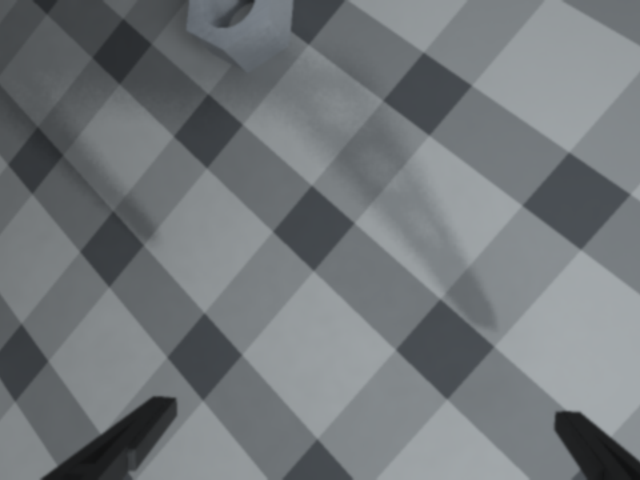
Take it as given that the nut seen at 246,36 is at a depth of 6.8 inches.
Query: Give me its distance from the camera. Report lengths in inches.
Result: The camera is 6.8 inches from the nut seen at 246,36.
